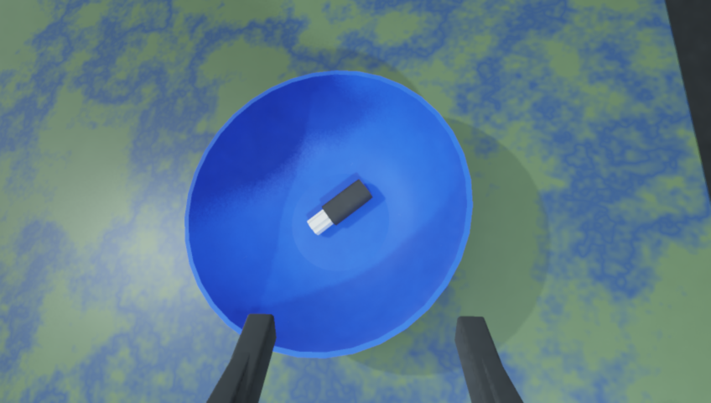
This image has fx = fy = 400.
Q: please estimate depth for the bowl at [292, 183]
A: 32.1 centimetres
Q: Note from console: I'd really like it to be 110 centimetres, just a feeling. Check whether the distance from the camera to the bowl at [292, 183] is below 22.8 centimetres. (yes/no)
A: no
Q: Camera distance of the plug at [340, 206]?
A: 29.5 centimetres
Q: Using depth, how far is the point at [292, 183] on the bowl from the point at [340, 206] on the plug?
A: 5.1 centimetres
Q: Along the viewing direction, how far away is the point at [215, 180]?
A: 29.1 centimetres
